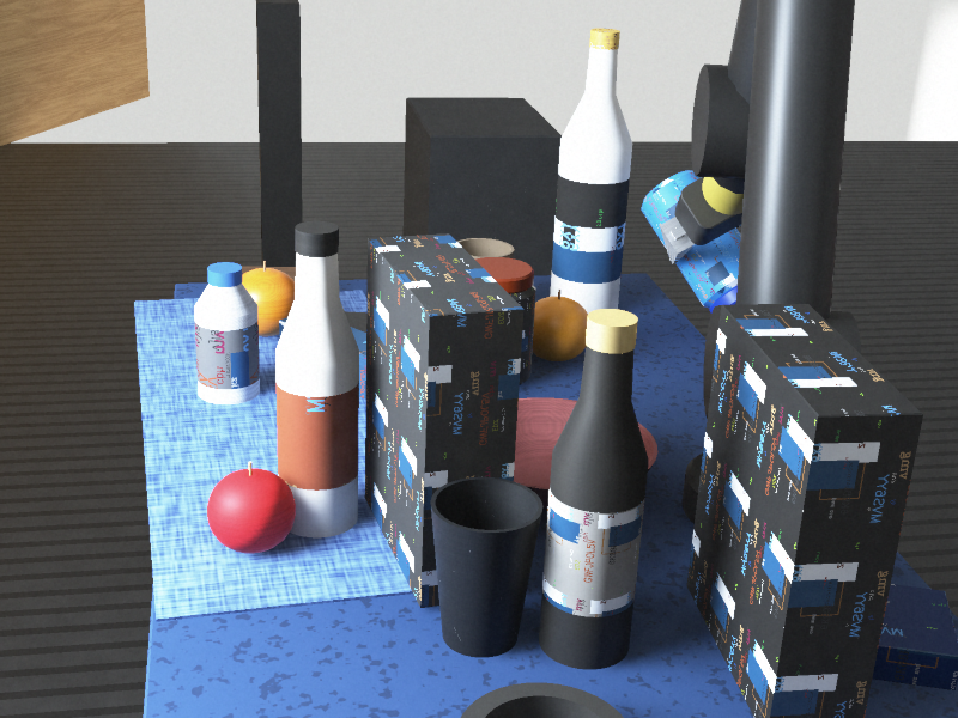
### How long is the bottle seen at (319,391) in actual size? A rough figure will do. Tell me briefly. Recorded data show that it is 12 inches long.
From what you told me, 12 inches.

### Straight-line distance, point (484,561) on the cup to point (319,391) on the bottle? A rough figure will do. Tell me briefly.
10 inches

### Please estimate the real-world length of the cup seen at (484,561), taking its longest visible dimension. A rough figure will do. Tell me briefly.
6 inches end to end.

